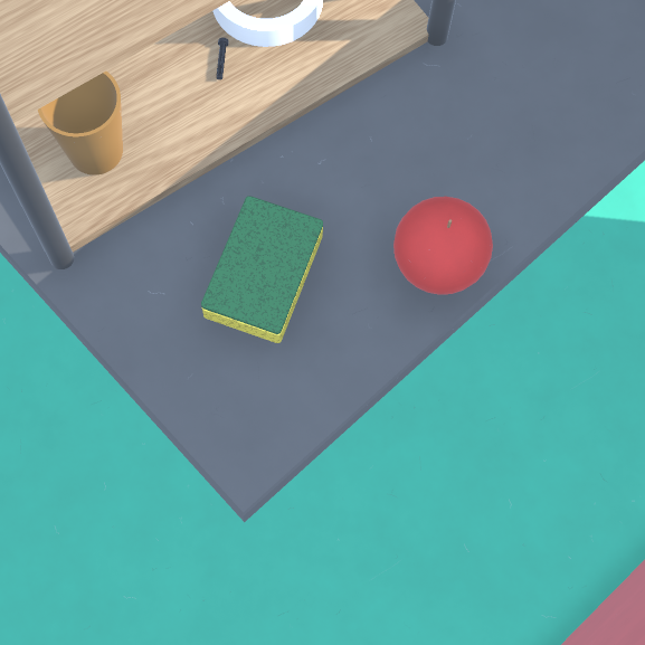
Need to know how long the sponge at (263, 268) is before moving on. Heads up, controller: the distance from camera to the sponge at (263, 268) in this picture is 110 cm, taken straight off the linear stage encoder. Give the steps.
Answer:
Distance ≈ 110.0 cm (your figure)
Edges: (238, 328), (286, 208)
Apparent size = √((286 − 238)² + (328 − 208)²) = 129 px
Focal length ≈ 1140 px
Actual size = distance × apparent size / focal length = 110.0 × 129 / 1140 = 12.4 cm
